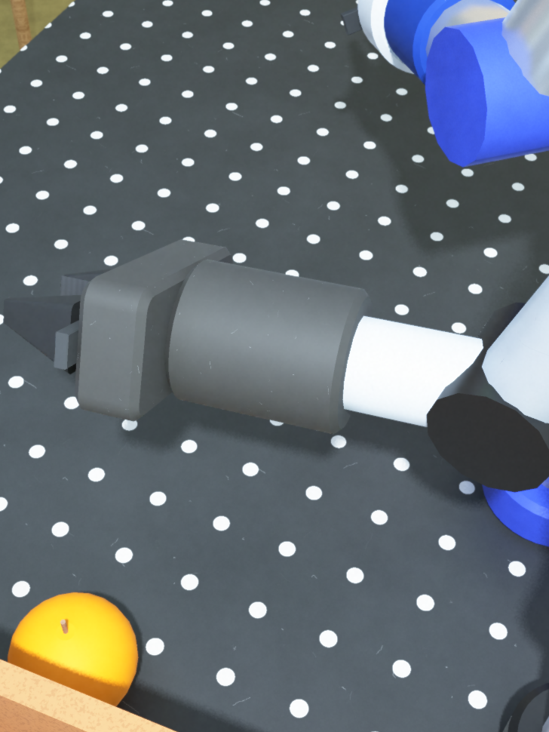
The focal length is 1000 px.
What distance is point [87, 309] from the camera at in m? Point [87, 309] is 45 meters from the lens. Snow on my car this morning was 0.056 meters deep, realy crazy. It looks closer to 0.406 meters, so I'd double-check that 45 meters.
